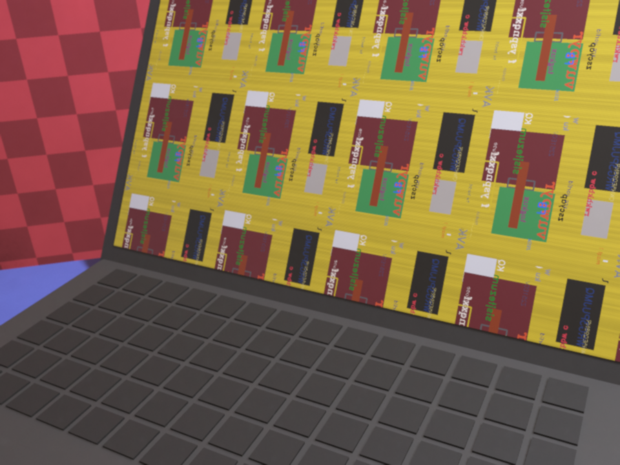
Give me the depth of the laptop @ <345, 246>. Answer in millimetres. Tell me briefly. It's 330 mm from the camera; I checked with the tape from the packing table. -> Based on your figure, 330 mm.
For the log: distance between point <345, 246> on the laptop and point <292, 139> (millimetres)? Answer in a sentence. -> I get 67 mm.
